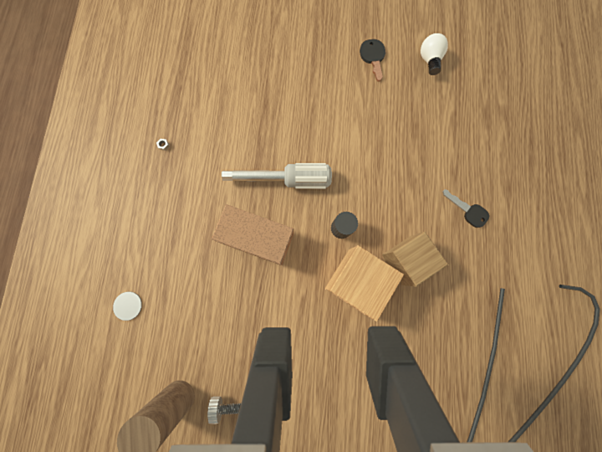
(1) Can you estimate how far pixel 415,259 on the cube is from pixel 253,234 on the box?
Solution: Straight line: 13.6 cm.
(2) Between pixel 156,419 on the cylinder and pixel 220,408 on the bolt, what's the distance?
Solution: Around 5.9 cm.
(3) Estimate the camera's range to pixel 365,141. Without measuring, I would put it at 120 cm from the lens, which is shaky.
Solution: 29.1 cm, roughly.
